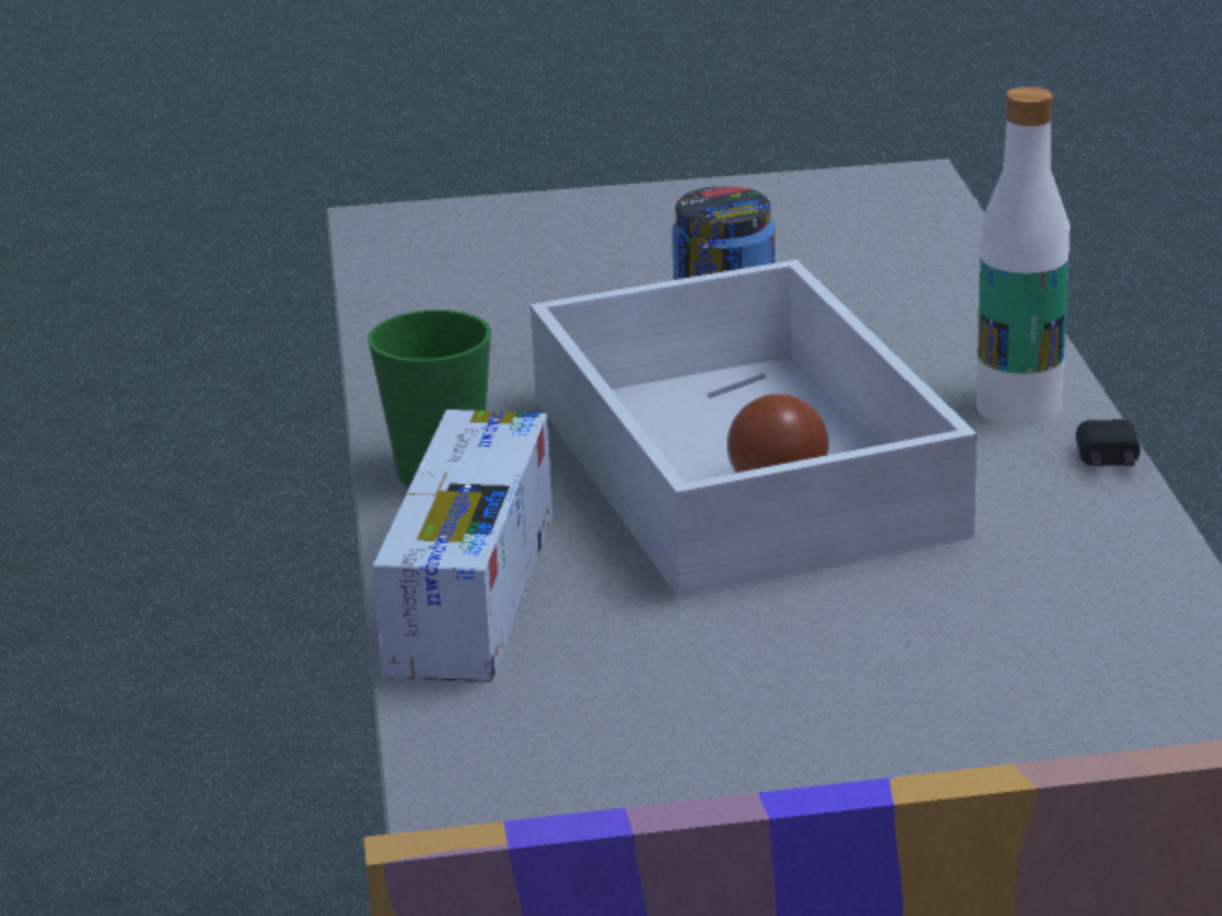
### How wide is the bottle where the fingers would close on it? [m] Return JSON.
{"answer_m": 0.06}

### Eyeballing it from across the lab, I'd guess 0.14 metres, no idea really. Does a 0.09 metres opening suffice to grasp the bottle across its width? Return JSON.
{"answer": true}

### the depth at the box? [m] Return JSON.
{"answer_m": 1.58}

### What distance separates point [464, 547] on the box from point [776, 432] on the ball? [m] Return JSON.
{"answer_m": 0.26}

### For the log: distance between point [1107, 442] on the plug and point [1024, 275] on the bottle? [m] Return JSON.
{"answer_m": 0.13}

